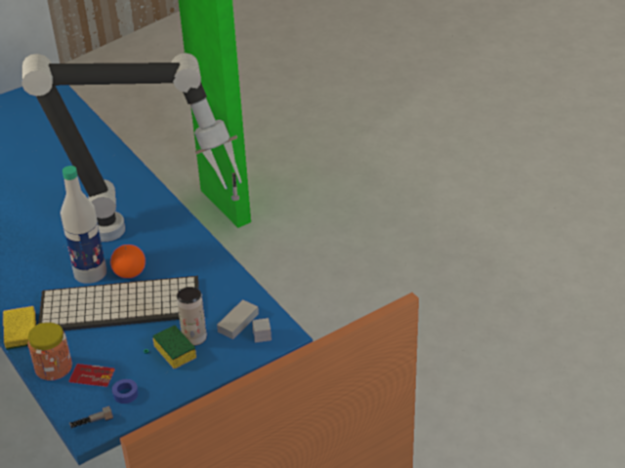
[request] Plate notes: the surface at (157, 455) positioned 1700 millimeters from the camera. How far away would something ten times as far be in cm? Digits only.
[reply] 1700
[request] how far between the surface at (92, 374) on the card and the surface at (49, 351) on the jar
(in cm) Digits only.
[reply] 10
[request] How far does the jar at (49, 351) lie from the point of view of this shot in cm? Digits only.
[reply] 216
